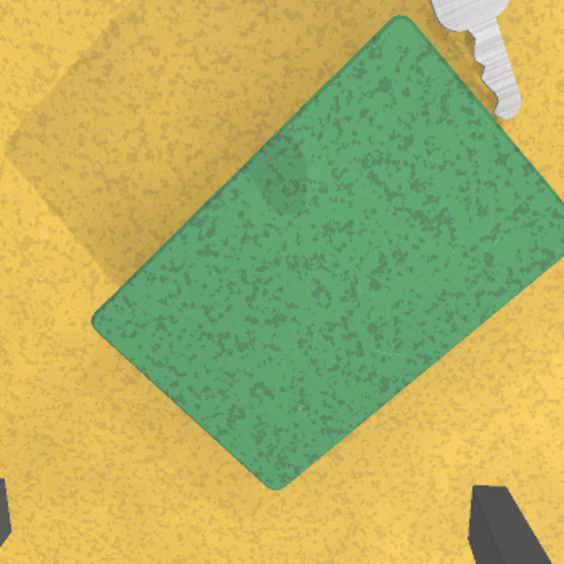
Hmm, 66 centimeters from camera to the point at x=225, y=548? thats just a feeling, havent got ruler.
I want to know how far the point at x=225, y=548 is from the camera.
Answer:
23.4 centimeters.
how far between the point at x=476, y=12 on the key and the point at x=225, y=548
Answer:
19 centimeters.
